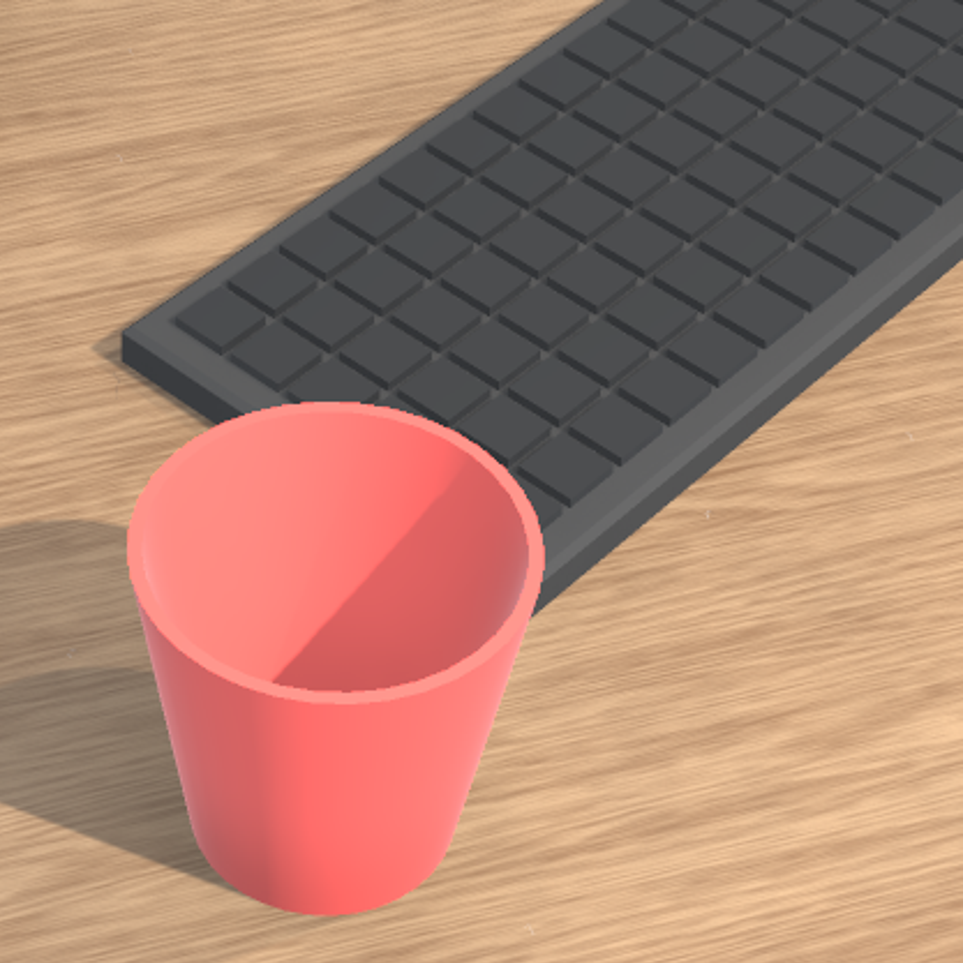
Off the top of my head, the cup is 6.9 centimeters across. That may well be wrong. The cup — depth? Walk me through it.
True span ≈ 7.8 cm
Opposite edges: (132, 586), (495, 714)
Span in pixels = √((495 - 132)² + (714 - 586)²) = 385 px
Focal length ≈ 3070 px
Depth = focal length × true span / span in pixels = 3070 × 7.8 / 385 = 62.2 cm
